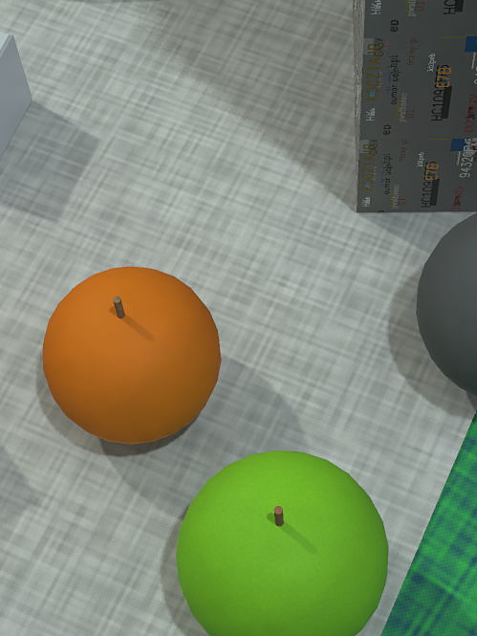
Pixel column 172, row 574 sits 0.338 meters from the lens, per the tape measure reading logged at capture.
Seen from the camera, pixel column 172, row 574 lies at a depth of 0.338 meters.
